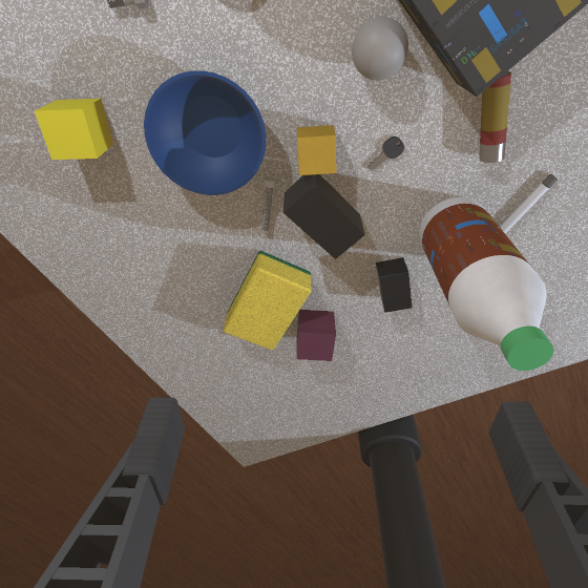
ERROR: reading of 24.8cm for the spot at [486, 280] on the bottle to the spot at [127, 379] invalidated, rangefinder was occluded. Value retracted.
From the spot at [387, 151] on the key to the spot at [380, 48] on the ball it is 9.8cm.
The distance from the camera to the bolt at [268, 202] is 42.2cm.
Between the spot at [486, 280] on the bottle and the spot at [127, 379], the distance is 159.8cm.
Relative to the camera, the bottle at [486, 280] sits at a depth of 32.4cm.
